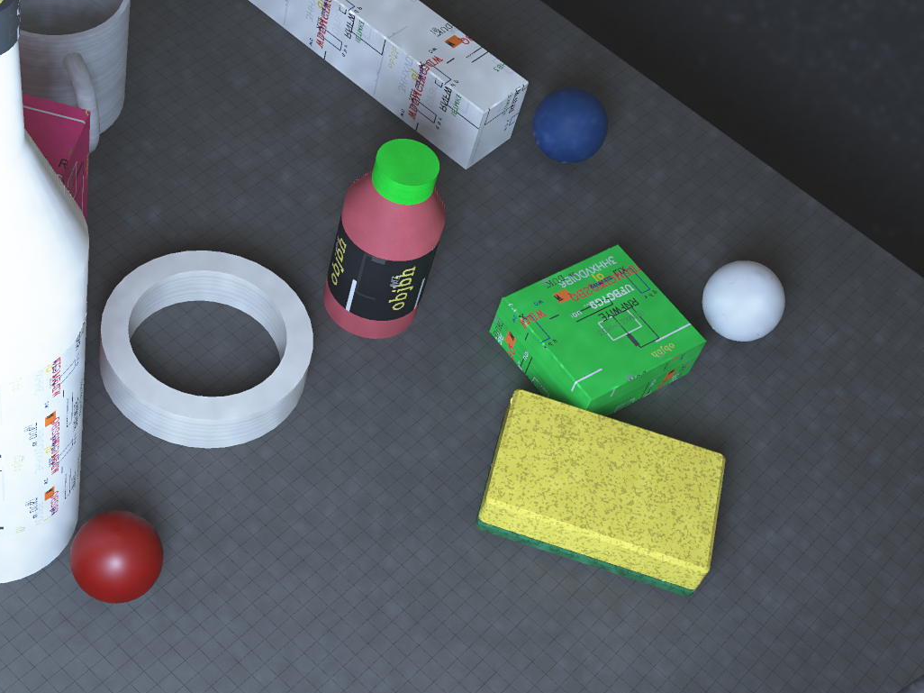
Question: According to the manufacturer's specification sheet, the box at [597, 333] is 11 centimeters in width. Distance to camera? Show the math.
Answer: Physical span ≈ 11.0 cm, as given
Edges: (535, 386), (655, 285)
Apparent span = √((655 − 535)² + (386 − 285)²) = 157 px
Focal length ≈ 1540 px
Depth = focal length × physical span / apparent span = 1540 × 11.0 / 157 = 107.9 cm
